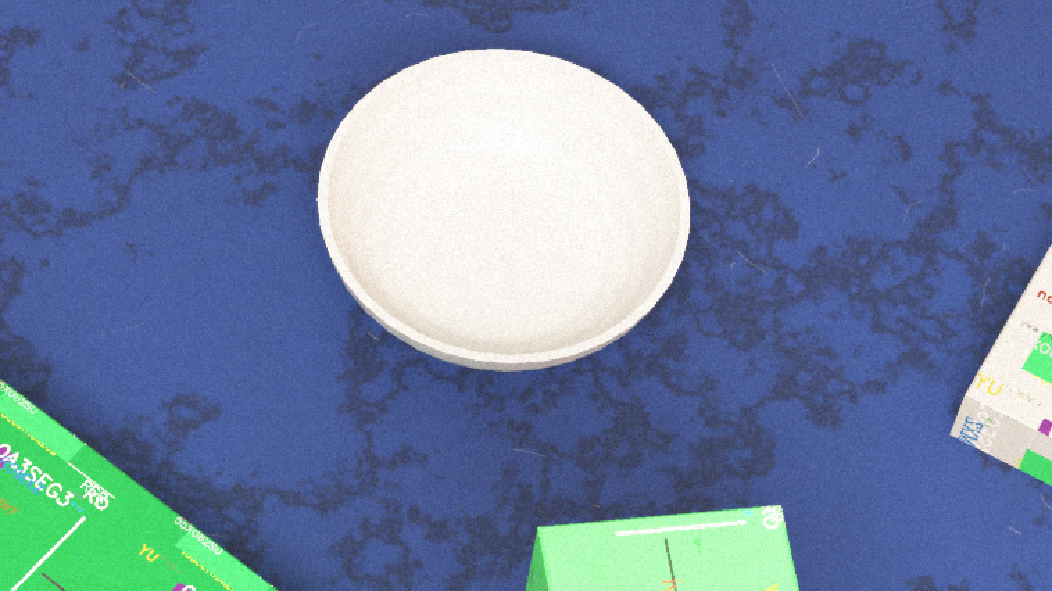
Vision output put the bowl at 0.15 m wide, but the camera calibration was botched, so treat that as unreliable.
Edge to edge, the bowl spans 0.12 m.
